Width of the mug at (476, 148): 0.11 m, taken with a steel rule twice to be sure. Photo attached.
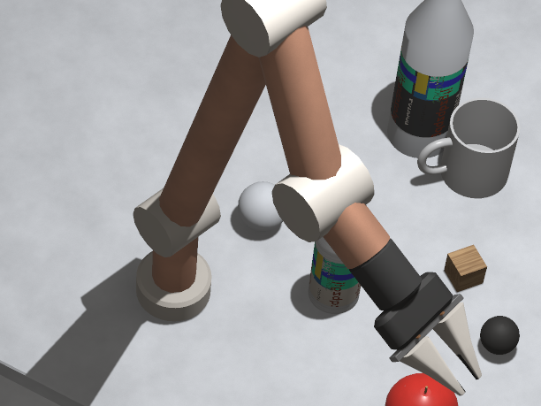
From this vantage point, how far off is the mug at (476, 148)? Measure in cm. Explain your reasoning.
Actual size ≈ 11.0 cm (as stated)
Opposite edges: (448, 128), (510, 166)
Size in the image = √((510 - 448)² + (166 - 128)²) = 73 px
Focal length ≈ 2230 px
Depth = focal length × actual size / size in the image = 2230 × 11.0 / 73 = 336.0 cm
